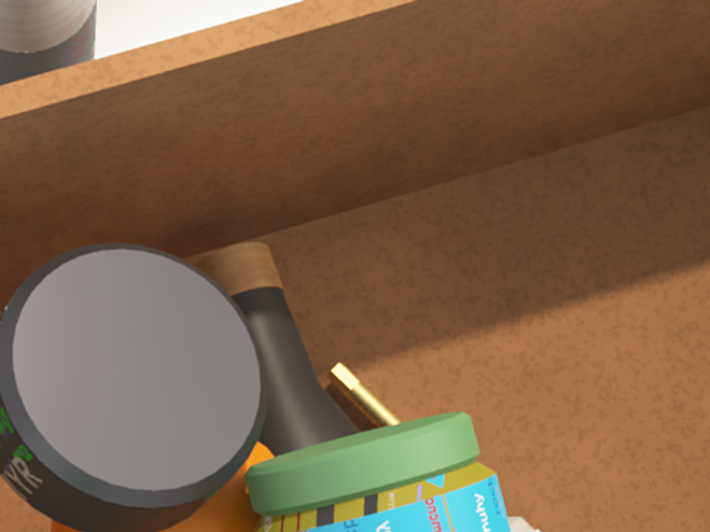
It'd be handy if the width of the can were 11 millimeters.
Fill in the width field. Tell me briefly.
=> 88 millimeters, roughly.
